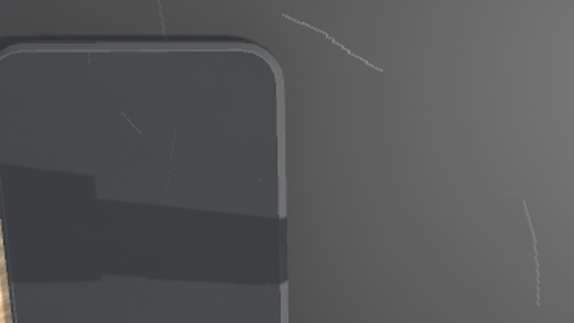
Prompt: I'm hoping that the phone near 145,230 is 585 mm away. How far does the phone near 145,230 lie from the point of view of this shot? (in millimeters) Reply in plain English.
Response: Measured from the camera, the phone near 145,230 is 219 mm away.

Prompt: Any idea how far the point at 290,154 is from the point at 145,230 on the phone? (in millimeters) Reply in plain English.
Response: Between the point at 145,230 on the phone and the point at 290,154, the distance is 44 mm.

